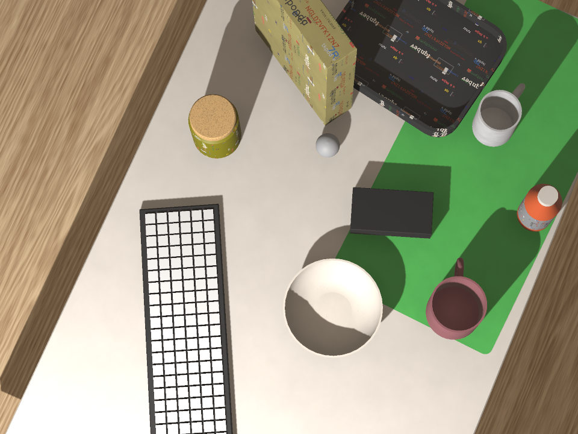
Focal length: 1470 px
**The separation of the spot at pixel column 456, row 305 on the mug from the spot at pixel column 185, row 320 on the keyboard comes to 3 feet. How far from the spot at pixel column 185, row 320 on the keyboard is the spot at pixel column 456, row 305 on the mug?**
3 feet

